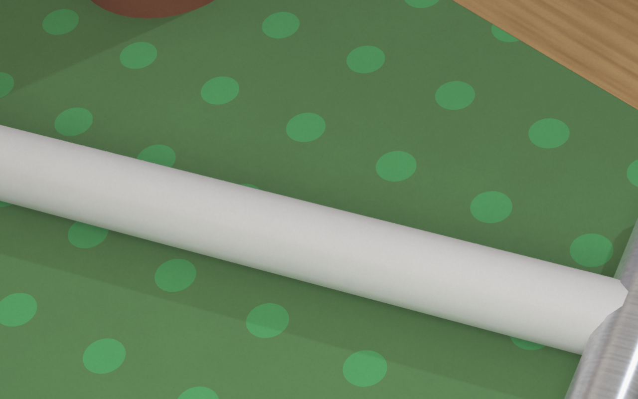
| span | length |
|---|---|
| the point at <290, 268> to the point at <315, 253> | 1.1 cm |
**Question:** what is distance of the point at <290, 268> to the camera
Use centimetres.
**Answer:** 57.3

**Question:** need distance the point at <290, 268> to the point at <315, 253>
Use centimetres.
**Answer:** 1.1

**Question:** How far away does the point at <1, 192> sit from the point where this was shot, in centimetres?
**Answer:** 60.8

